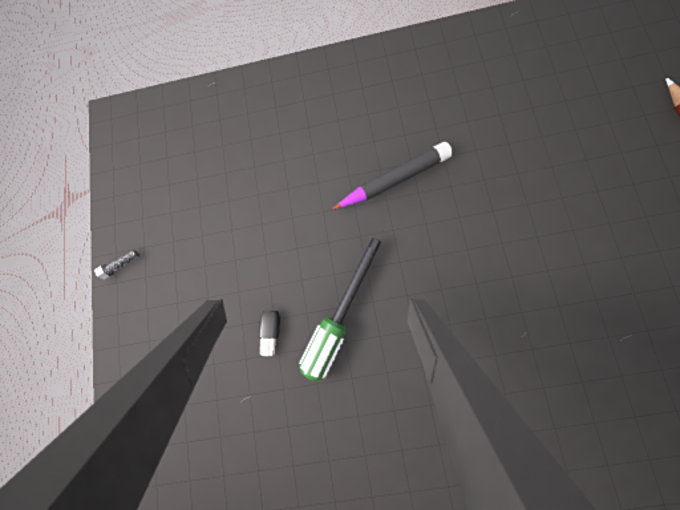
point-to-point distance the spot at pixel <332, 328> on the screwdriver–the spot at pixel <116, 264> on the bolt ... 9.1in.
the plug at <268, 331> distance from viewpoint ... 10.1in.
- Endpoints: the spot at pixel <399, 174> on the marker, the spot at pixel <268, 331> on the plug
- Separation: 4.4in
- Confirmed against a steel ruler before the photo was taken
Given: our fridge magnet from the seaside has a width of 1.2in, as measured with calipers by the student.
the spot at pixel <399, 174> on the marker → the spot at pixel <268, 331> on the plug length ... 4.4in.
